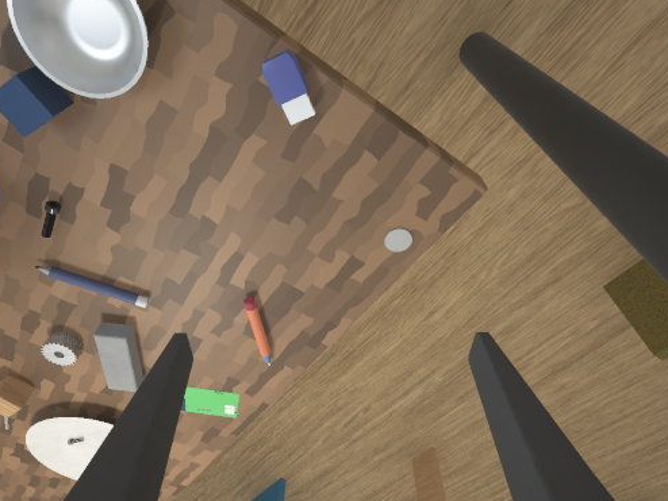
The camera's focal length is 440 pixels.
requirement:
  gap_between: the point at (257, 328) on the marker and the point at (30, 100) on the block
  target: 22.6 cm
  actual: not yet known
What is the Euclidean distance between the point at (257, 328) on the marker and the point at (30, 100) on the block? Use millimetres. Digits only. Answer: 279
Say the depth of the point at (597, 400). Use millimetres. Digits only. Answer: 2049
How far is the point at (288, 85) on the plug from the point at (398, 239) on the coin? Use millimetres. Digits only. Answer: 167
